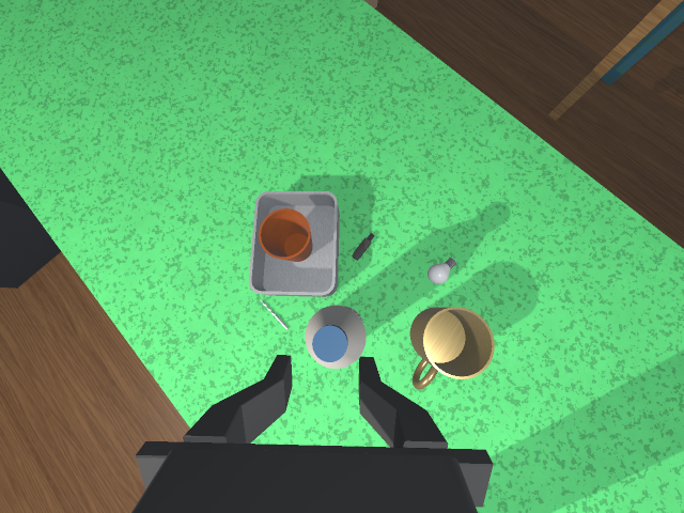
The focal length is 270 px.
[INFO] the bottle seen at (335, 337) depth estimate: 23 cm.
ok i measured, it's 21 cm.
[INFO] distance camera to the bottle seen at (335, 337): 21 cm.
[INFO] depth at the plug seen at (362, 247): 40 cm.
